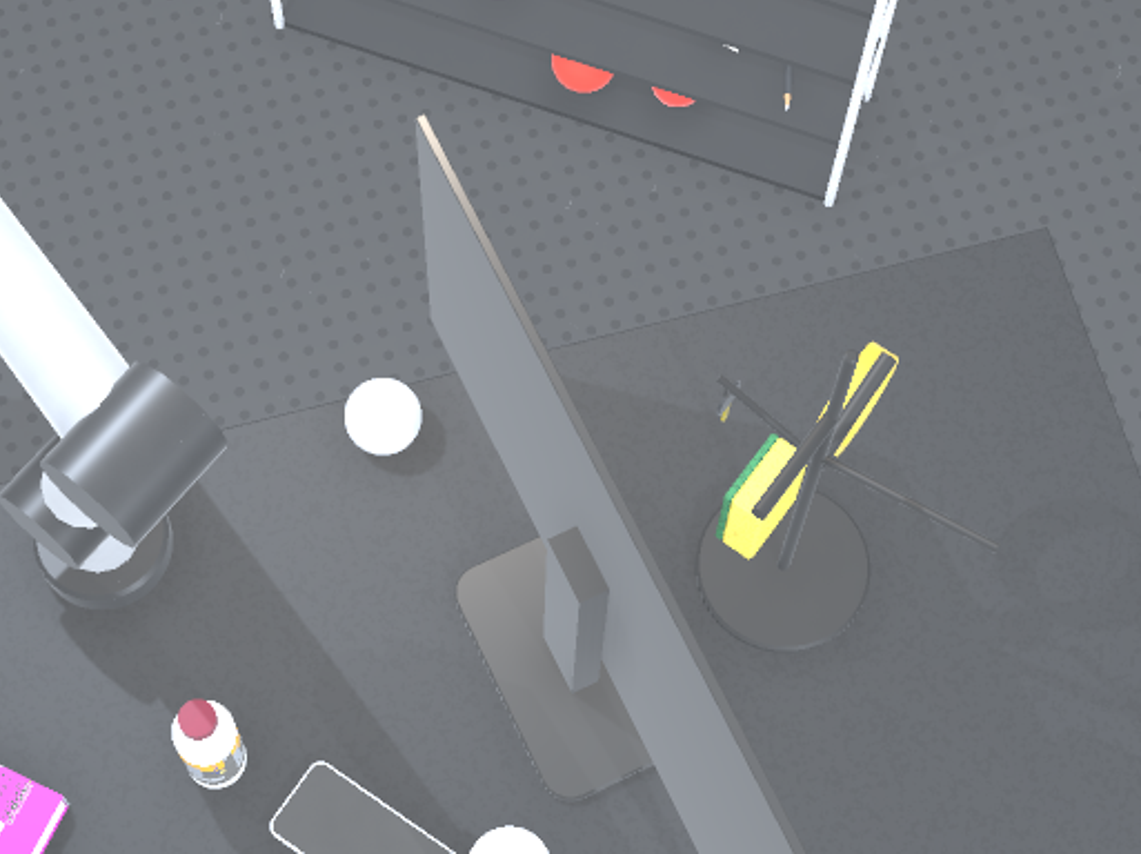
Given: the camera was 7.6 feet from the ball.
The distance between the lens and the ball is 7.6 feet.
